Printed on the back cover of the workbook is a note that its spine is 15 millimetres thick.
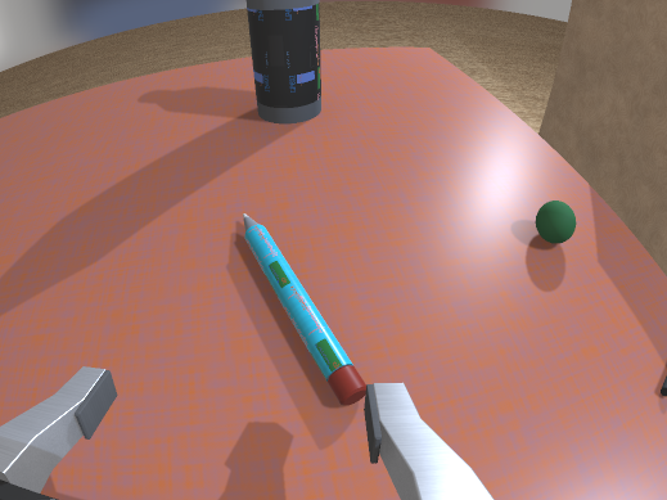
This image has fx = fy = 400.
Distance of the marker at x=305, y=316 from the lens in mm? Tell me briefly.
The marker at x=305, y=316 is at a depth of 173 millimetres.

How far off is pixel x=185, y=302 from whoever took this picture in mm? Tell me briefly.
The depth of pixel x=185, y=302 is 193 millimetres.

